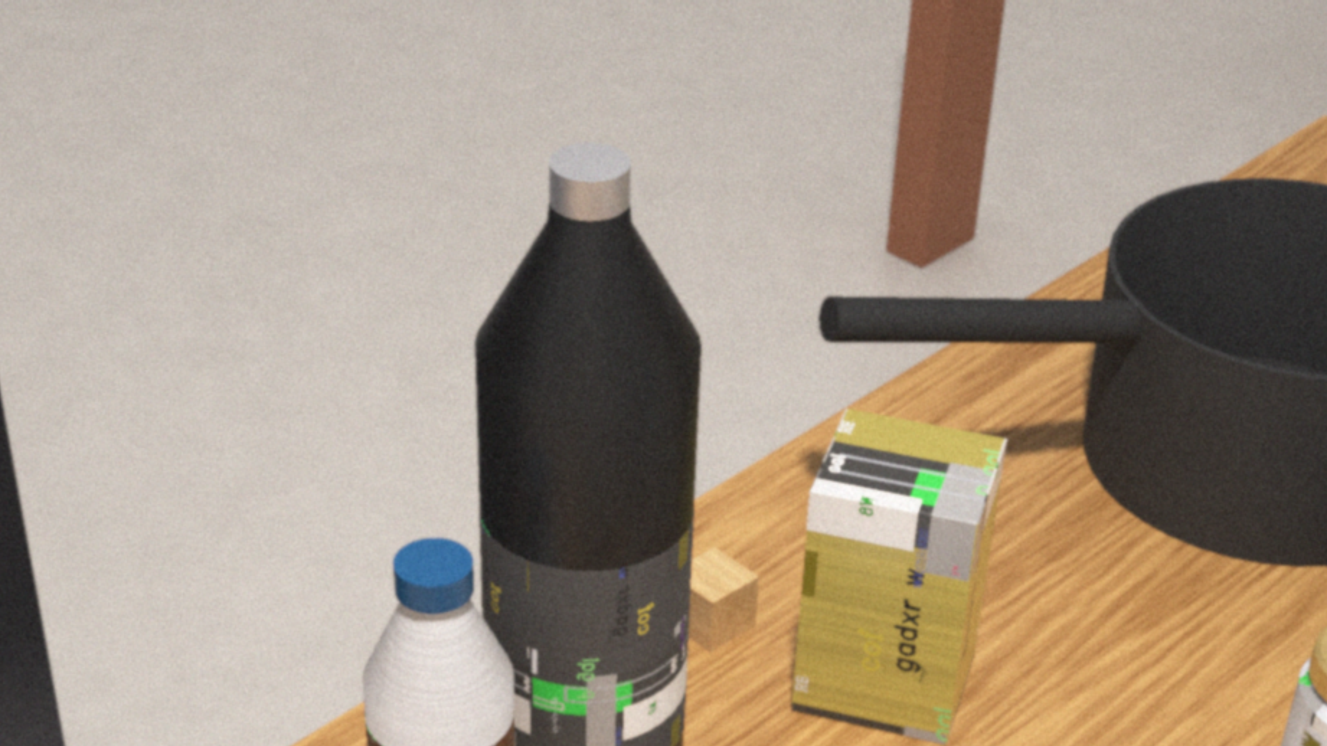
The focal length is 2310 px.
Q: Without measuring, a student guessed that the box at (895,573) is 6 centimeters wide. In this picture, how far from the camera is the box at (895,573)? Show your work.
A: Physical size ≈ 7.9 cm
Opposite edges: (805, 563), (983, 589)
Apparent size = √((983 - 805)² + (589 - 563)²) = 180 px
Depth = focal length × physical size / apparent size = 2310 × 7.9 / 180 = 101.4 cm
